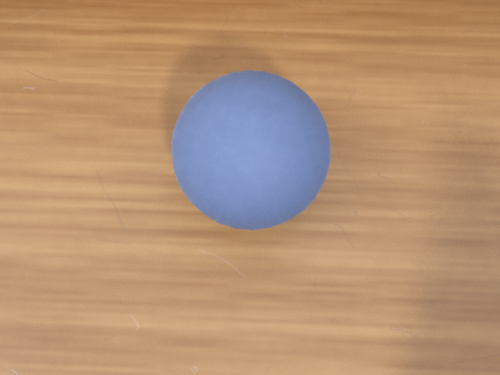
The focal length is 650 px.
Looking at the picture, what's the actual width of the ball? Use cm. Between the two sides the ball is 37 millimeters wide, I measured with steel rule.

3.7 centimeters

